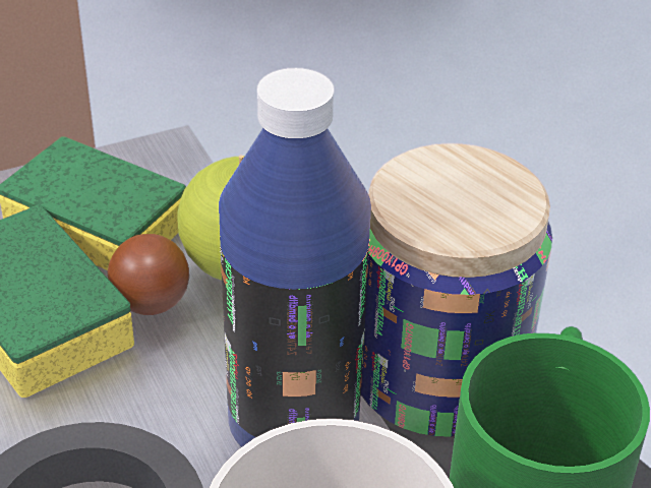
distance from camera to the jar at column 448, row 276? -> 54.8 cm
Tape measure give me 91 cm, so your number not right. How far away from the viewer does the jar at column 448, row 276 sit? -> 91 cm
